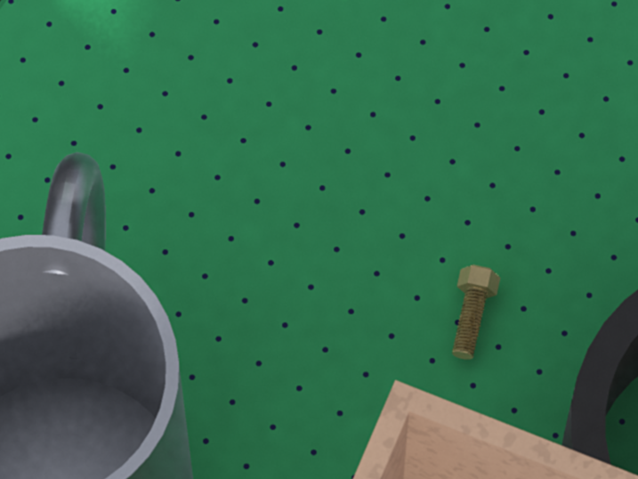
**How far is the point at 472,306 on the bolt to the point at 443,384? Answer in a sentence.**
They're about 22 millimeters apart.

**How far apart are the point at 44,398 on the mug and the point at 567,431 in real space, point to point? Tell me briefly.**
140 millimeters

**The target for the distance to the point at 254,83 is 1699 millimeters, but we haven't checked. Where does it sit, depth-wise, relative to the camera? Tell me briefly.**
Roughly 929 millimeters.

